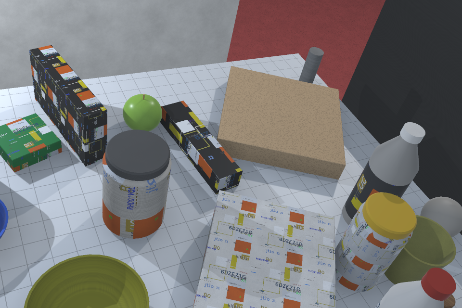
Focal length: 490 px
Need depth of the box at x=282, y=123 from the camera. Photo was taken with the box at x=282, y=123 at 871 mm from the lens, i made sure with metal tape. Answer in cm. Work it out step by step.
Distance from the camera = 87.1 cm, as given
Answer: 87.1 cm
